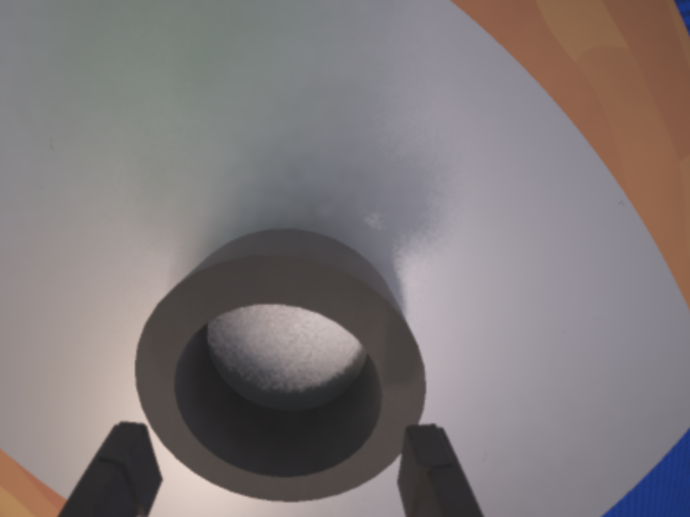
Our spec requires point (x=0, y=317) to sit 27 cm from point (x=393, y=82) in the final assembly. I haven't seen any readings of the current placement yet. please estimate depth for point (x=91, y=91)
approximately 14.4 cm
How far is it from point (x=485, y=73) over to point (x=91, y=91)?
approximately 17.5 cm
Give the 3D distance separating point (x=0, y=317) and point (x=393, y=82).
approximately 24.3 cm
